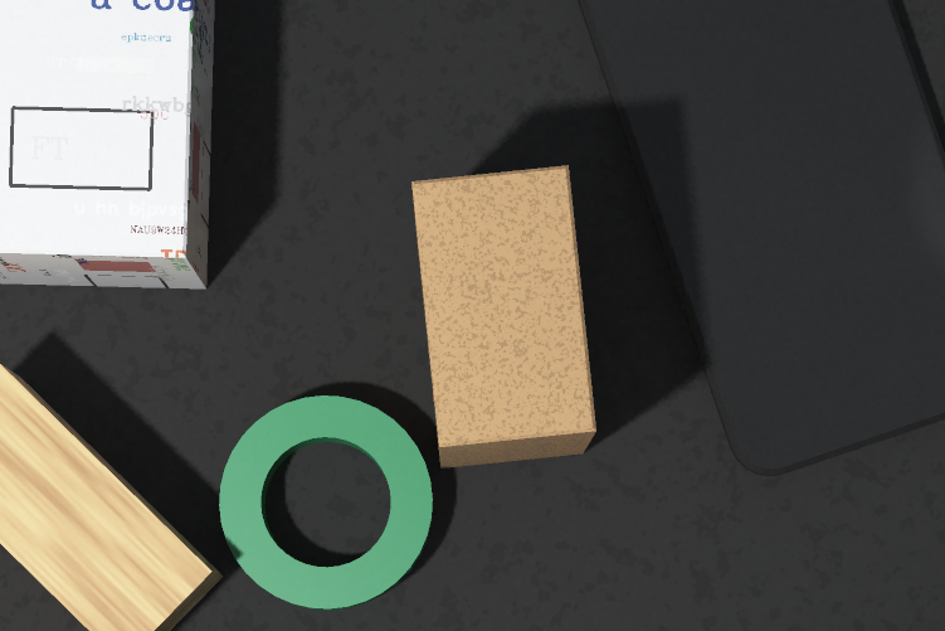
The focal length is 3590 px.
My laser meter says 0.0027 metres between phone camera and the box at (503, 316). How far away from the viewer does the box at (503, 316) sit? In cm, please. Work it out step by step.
0.0027 metres can't be right, so I'll go by the picture.
Physical size: about 3.6 cm
Endpoints: (425, 325), (583, 308)
Size in pixels = sqrt((583 - 425)^2 + (325 - 308)^2) = 159 px
Distance from the camera = focal length * physical size / size in pixels = 3590 * 3.6 / 159 = 81.3 cm
